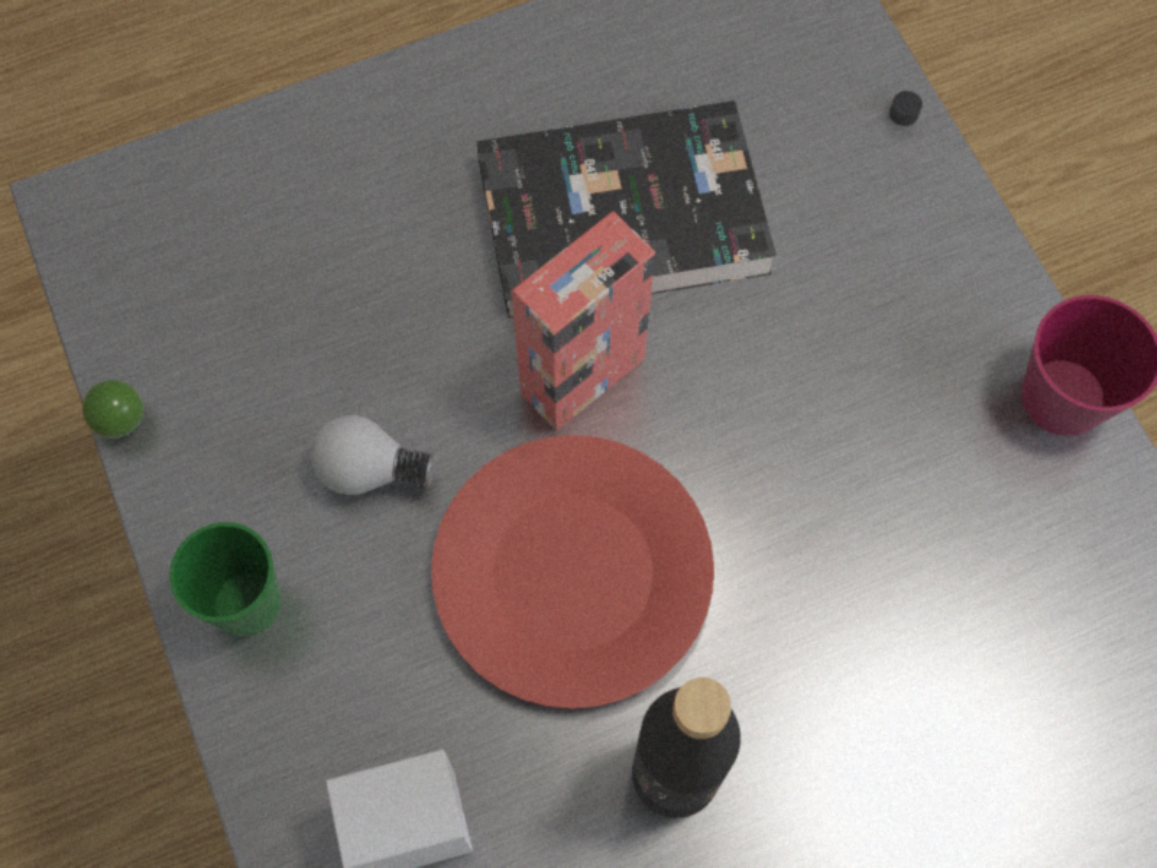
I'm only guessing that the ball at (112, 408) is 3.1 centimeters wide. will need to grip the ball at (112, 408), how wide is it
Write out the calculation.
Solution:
Distance ≈ 106.5 cm
Edges: (92, 388), (133, 428)
Size in the image = √((133 − 92)² + (428 − 388)²) = 57 px
Focal length ≈ 1480 px
Real size = distance × size in the image ÷ focal length = 106.5 × 57 ÷ 1480 = 4.1 cm
